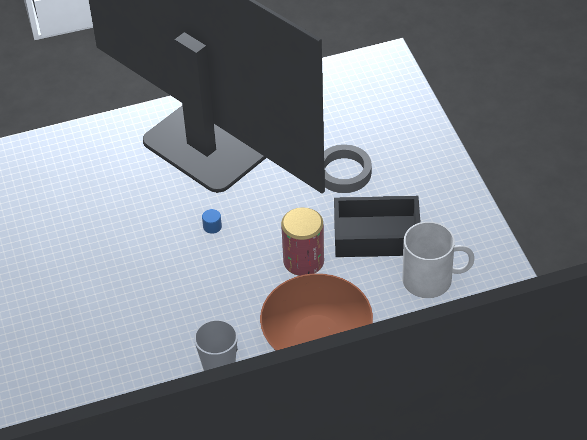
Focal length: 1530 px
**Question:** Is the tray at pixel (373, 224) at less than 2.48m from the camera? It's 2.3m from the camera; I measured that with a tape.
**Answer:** Yes

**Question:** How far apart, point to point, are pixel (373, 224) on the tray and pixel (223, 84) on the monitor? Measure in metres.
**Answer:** 0.31m

